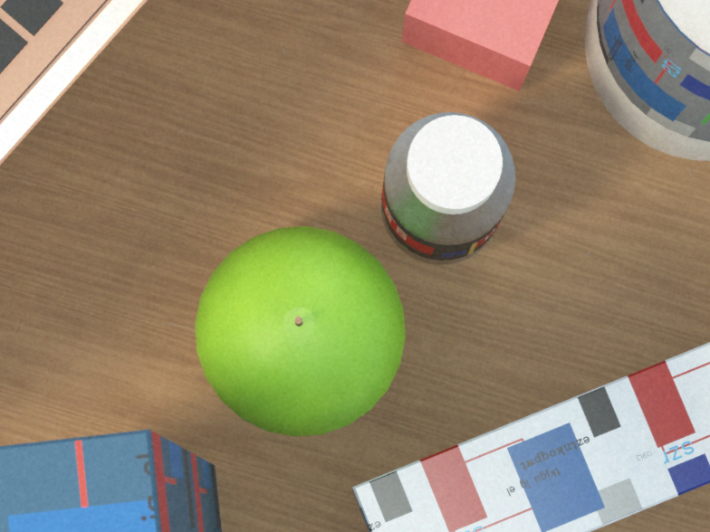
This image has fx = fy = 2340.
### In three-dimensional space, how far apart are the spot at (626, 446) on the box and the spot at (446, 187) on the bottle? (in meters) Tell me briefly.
Just about 0.119 metres.

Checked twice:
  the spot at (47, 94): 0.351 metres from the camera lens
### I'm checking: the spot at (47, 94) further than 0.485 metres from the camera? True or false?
false

